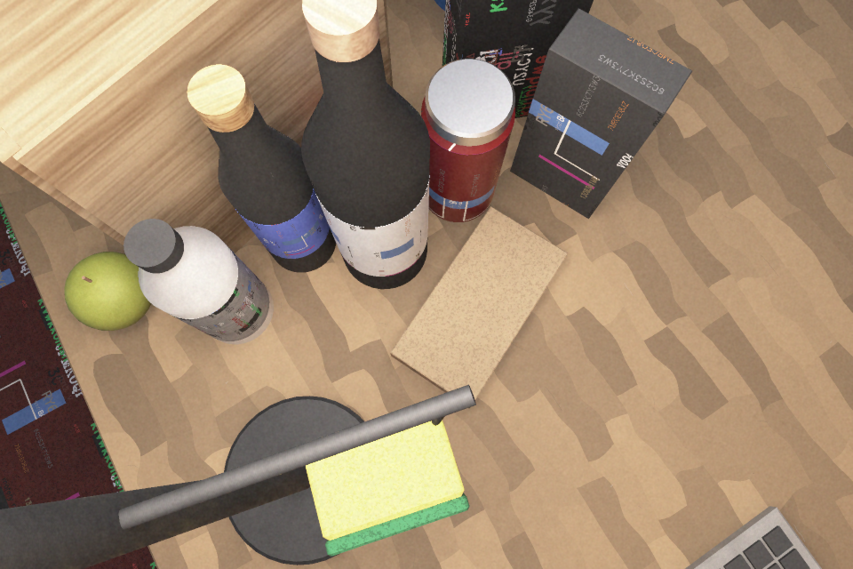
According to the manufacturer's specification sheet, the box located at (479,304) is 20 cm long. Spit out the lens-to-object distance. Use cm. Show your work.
Actual size = 20.0 cm (from the question)
Opposite edges: (429, 382), (526, 229)
Size in pixels = √((526 − 429)² + (382 − 229)²) = 181 px
Focal length ≈ 590 px
Depth = focal length × actual size / size in pixels = 590 × 20.0 / 181 = 65.2 cm
